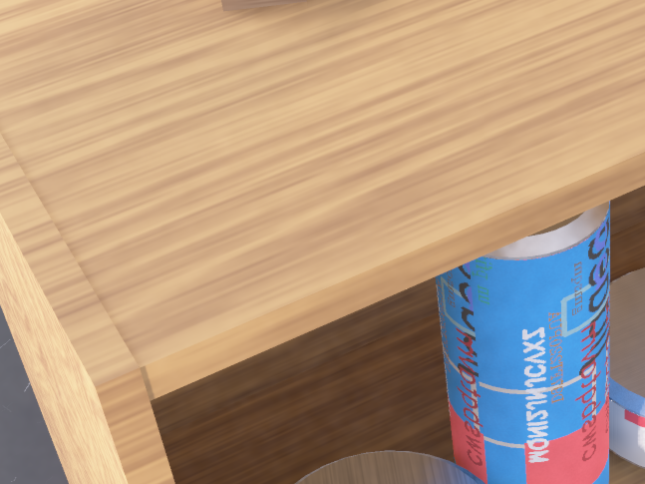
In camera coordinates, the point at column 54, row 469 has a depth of 32.1 inches.
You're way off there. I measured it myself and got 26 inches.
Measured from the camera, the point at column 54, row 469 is 26 inches away.
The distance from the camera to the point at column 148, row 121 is 10.4 inches.
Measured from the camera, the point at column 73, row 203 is 9.7 inches away.
